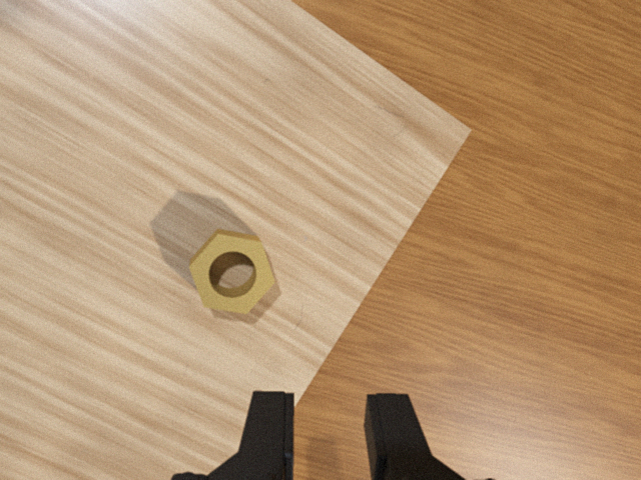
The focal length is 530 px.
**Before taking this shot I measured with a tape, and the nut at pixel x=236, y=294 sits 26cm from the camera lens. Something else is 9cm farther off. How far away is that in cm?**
35cm

